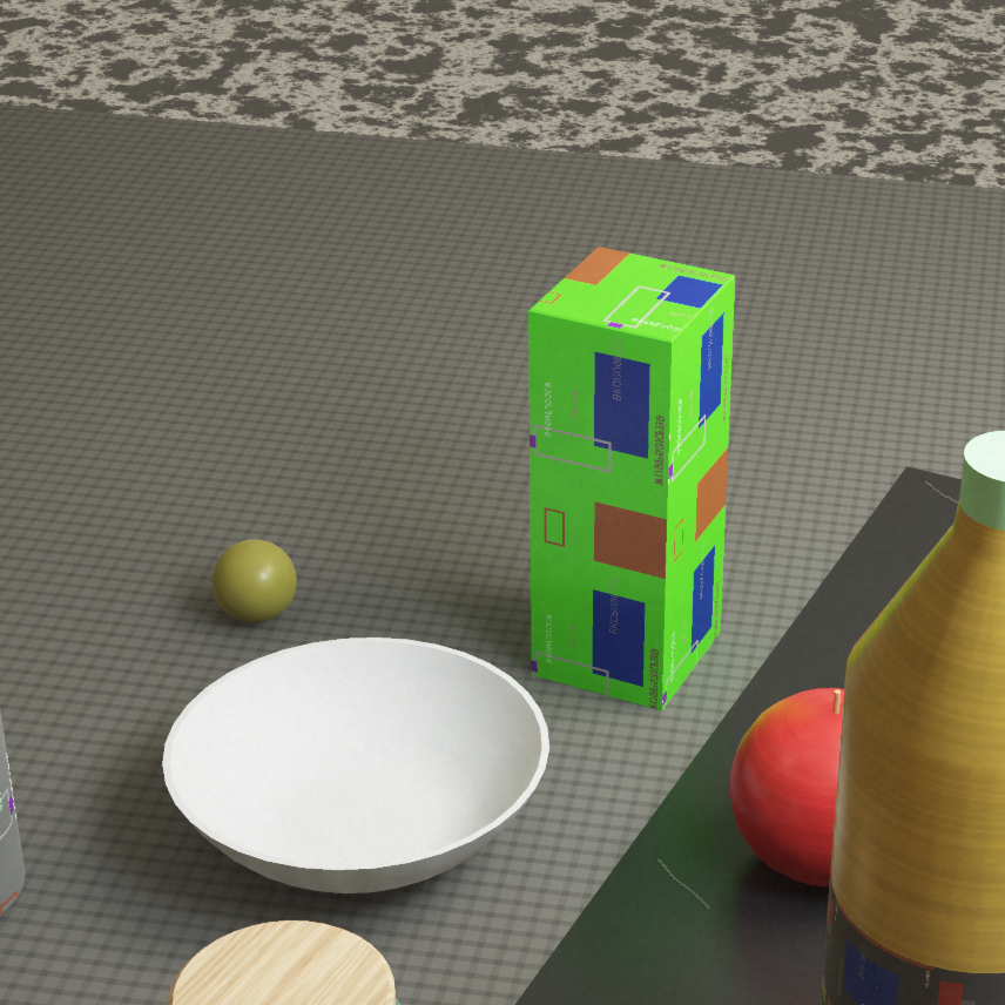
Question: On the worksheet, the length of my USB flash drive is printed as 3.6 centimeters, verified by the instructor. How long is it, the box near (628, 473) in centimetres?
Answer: 20.4 centimeters

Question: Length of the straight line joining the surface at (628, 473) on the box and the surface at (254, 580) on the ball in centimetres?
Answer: 20.3 centimeters

